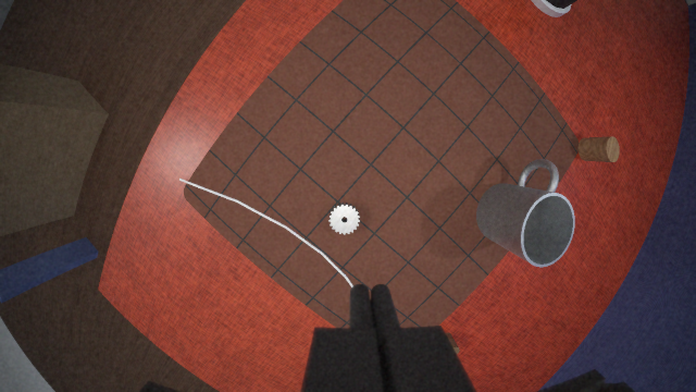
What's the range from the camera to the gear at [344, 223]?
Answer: 314mm
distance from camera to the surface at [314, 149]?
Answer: 321mm
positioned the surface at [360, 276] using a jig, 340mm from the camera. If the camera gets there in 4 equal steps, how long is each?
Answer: 85mm
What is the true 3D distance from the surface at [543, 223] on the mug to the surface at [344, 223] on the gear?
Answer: 243mm
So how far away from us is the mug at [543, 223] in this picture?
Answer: 282mm
